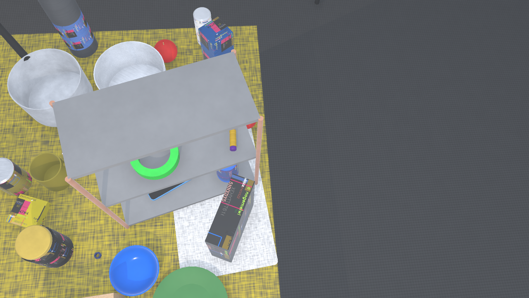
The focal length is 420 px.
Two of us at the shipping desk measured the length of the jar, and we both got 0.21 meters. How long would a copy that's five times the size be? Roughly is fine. That comes to 1.05 meters.
